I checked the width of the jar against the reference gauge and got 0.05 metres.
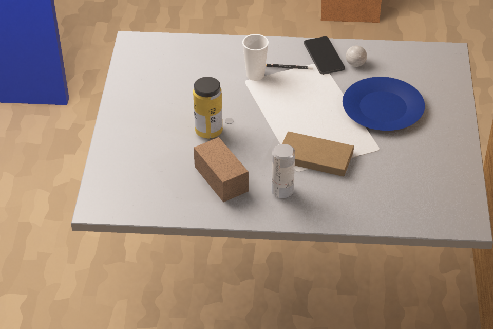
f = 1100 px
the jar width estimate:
0.05 metres
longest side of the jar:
0.12 metres
